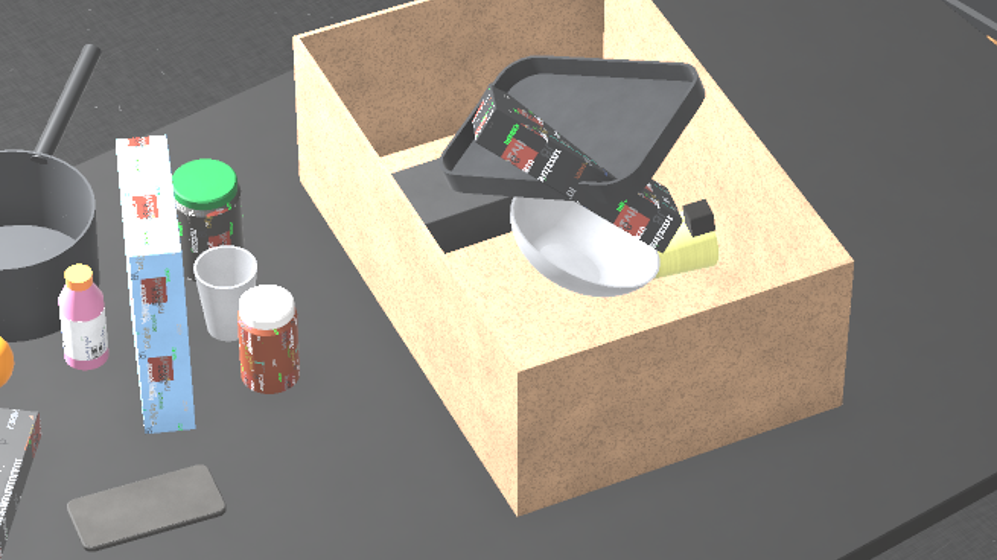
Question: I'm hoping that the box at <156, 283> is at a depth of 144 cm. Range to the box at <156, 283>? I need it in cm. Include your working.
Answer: Real span ≈ 32.5 cm
Edge pixels: (143, 137), (170, 431)
Span in the image = sqrt((170 - 143)^2 + (431 - 137)^2) = 295 px
Focal length ≈ 3930 px
Depth = focal length * real span / span in the image = 3930 * 32.5 / 295 = 433.0 cm
